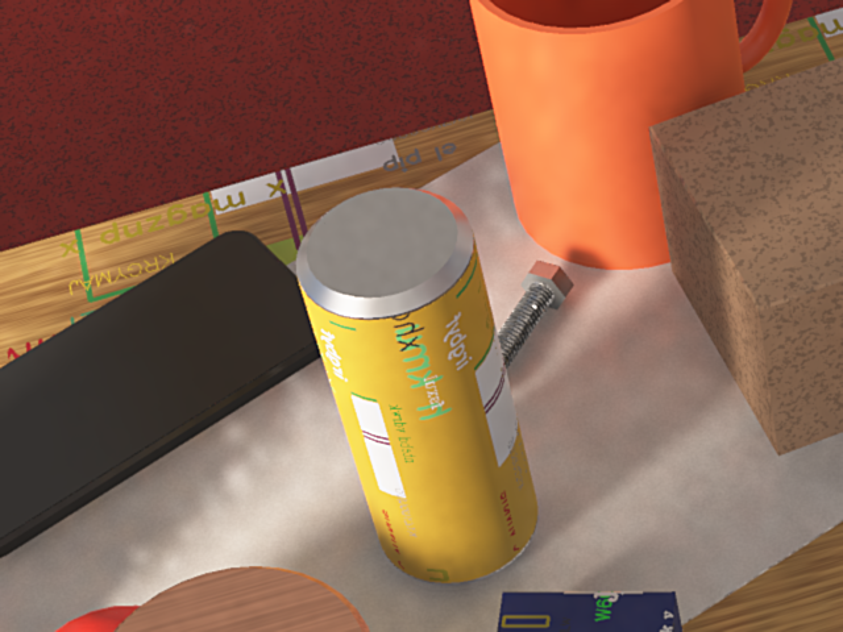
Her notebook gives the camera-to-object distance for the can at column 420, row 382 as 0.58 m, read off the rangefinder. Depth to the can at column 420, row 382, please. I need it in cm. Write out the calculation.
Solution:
Depth ≈ 58.0 cm (from the question)
No estimate is needed, so the answer is 58.0 cm.
